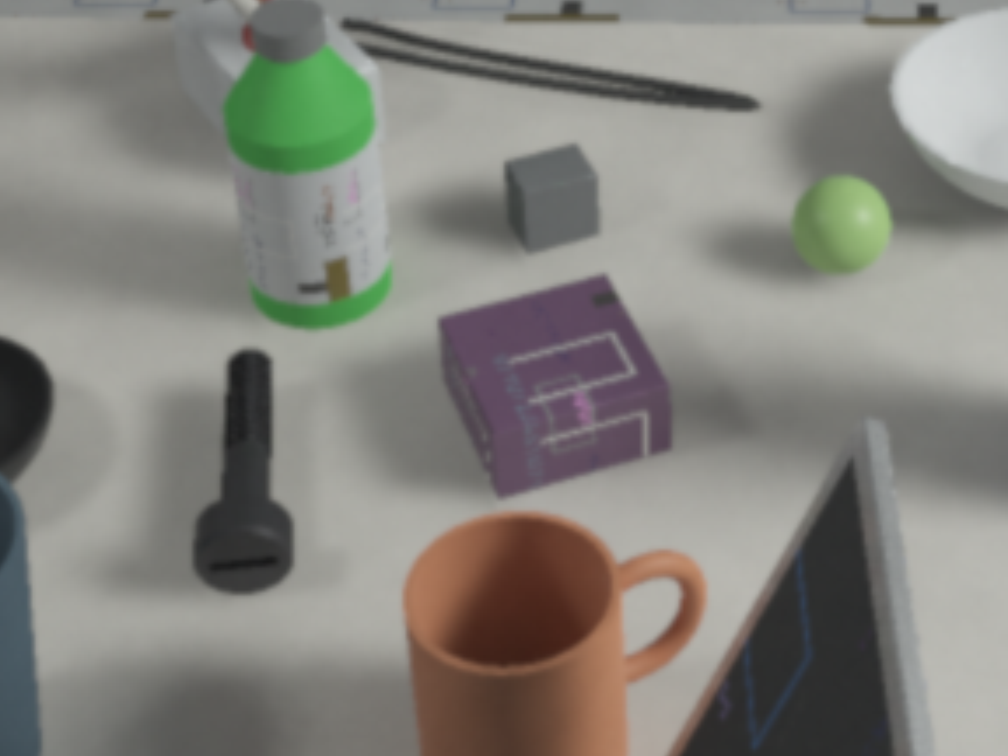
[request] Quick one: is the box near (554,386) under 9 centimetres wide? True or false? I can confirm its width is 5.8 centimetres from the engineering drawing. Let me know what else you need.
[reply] True
